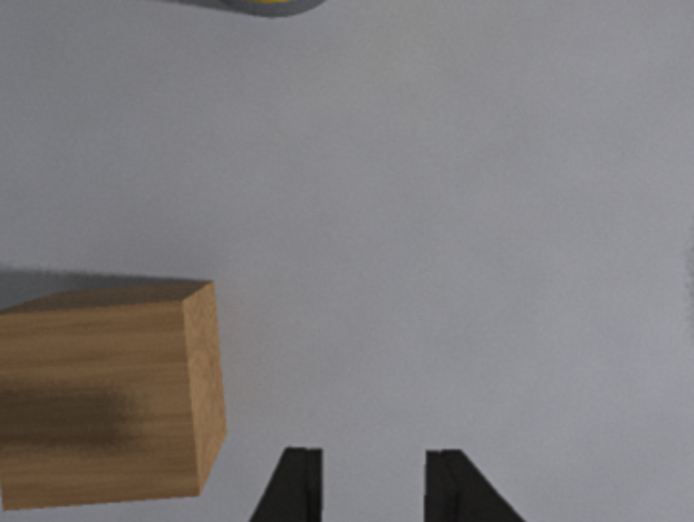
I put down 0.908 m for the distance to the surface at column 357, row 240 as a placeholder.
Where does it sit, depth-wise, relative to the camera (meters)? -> Around 0.201 m.
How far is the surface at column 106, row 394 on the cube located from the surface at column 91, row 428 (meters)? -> Around 0.009 m.
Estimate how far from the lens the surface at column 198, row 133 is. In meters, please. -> Around 0.197 m.
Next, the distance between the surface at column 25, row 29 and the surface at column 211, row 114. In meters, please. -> Around 0.056 m.
